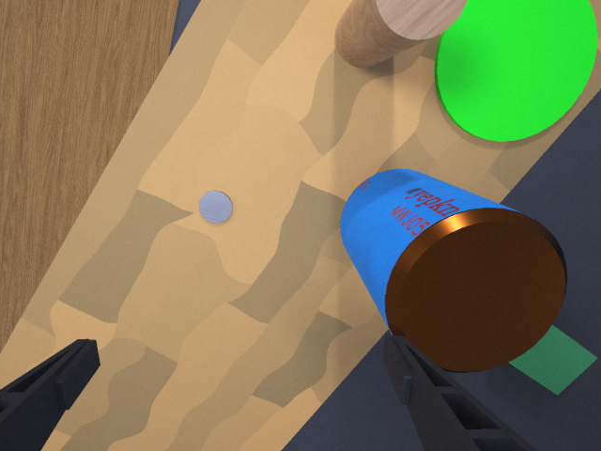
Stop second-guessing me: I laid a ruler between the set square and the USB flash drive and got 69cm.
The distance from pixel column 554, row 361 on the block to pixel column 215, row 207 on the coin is 26cm.
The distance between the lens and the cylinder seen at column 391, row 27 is 14cm.
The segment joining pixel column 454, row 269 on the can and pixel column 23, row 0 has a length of 125cm.
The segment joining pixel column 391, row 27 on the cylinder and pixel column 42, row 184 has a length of 122cm.
